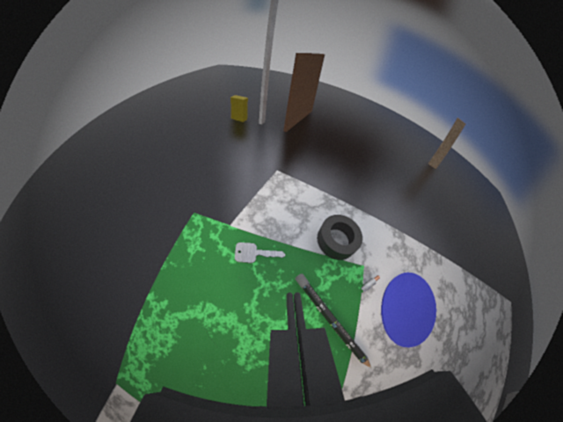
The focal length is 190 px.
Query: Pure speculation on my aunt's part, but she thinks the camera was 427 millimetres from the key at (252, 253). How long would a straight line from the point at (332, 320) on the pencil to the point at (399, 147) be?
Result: ~2639 millimetres
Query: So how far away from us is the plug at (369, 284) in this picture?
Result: ~186 millimetres
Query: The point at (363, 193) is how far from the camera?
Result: ~1383 millimetres
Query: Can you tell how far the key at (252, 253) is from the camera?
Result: ~201 millimetres
